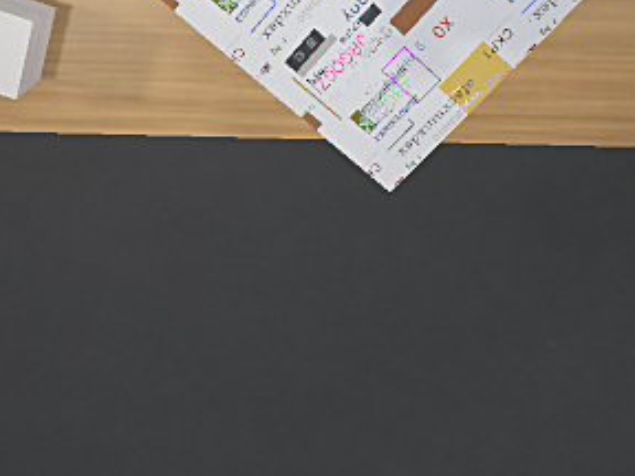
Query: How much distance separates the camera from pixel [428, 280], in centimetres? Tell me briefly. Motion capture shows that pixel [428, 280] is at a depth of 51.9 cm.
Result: It's 51.9 cm, as stated.
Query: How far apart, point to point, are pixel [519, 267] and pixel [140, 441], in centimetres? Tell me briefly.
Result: I get 29.5 cm.
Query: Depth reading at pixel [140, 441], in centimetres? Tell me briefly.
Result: Depth: 56.9 cm.
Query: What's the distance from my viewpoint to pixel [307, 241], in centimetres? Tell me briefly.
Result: The camera is 50.3 cm from pixel [307, 241].
